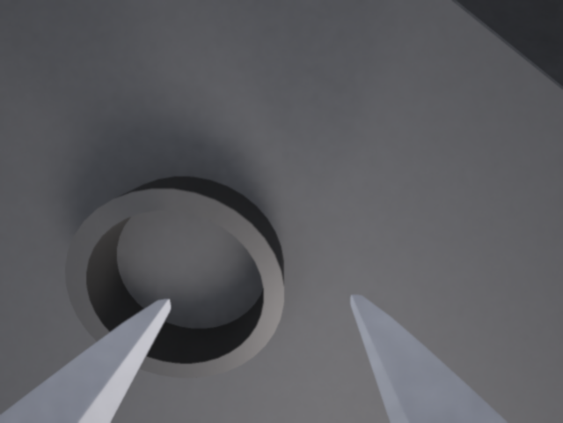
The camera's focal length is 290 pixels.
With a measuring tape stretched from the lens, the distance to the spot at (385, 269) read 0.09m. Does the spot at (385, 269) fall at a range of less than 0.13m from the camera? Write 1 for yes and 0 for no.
1
